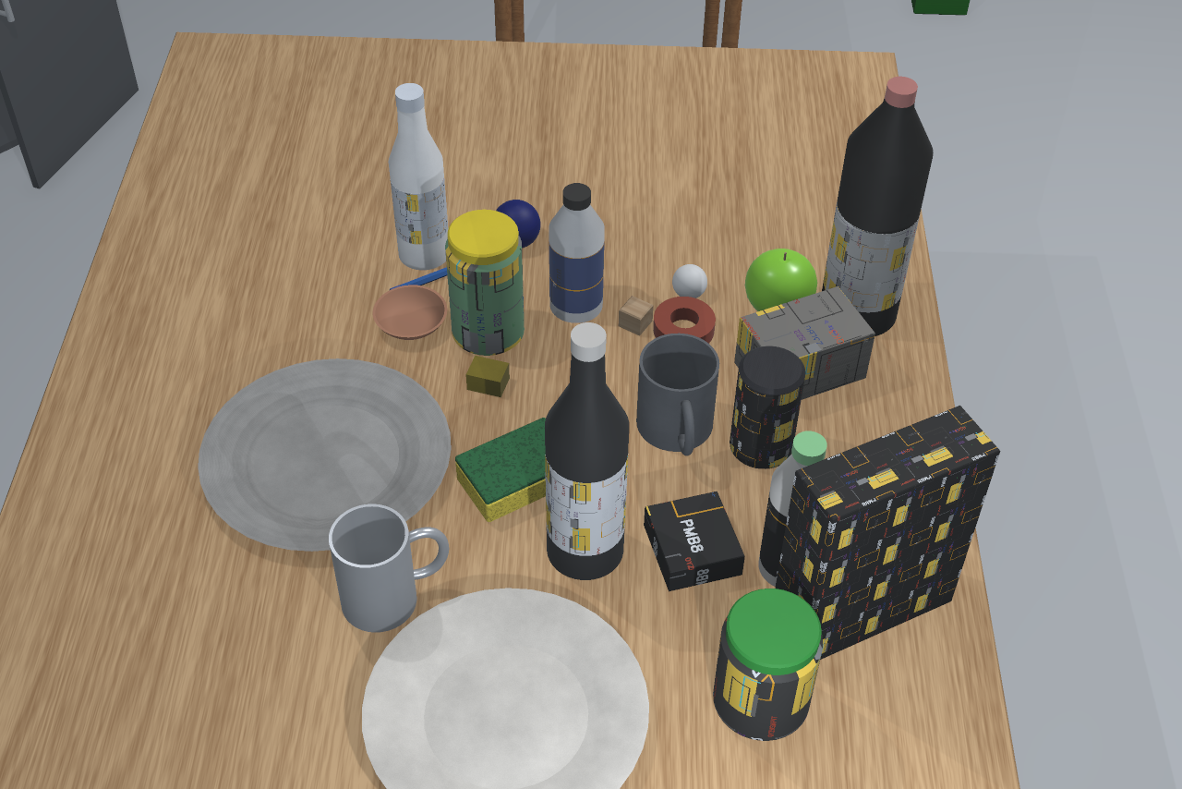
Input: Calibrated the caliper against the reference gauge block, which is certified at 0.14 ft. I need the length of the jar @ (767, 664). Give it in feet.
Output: 0.5 ft
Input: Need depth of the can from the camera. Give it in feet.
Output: 4.9 ft
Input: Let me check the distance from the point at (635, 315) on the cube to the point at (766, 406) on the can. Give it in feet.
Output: 0.8 ft
